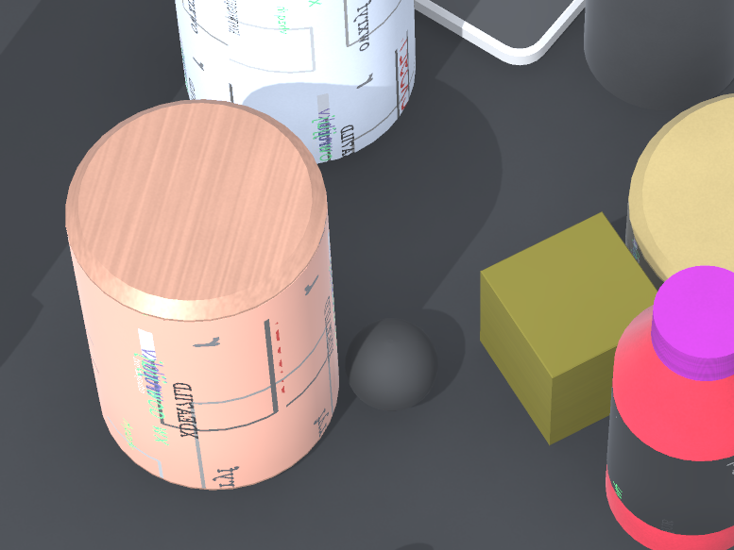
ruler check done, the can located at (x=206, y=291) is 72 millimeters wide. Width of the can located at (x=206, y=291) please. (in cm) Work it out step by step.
Physical span = 7.2 cm, as given
There's nothing to calculate: the width is 7.2 cm.
